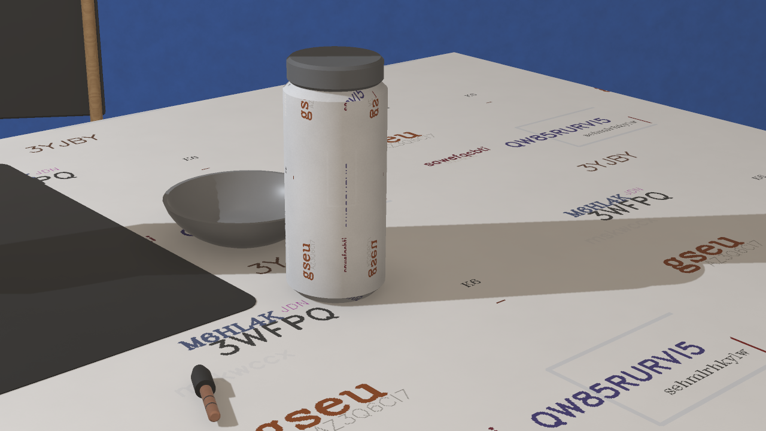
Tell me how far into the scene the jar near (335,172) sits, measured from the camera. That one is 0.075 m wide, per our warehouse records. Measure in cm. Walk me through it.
Real size ~ 7.5 cm (from the question)
Opposite edges: (284, 174), (386, 174)
Size in pixels = 386 - 284 = 102 px
Focal length ~ 1160 px
Depth = focal length * real size / size in pixels = 1160 * 7.5 / 102 = 85.3 cm
